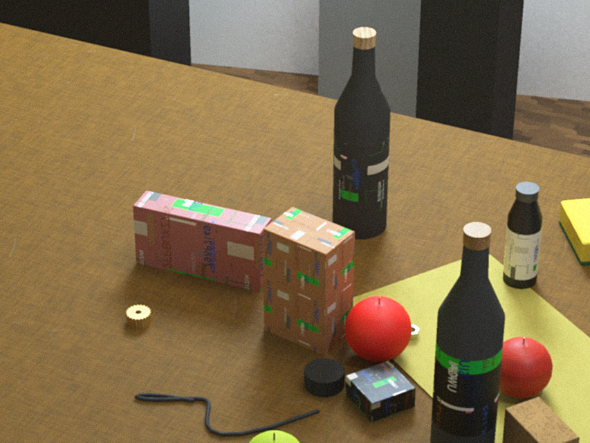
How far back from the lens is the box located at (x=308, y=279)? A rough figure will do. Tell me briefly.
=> I'd say 2.2 m.
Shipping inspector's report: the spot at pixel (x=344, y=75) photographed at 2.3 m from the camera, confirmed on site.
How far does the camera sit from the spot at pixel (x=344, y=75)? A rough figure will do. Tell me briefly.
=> That's 2.3 m.
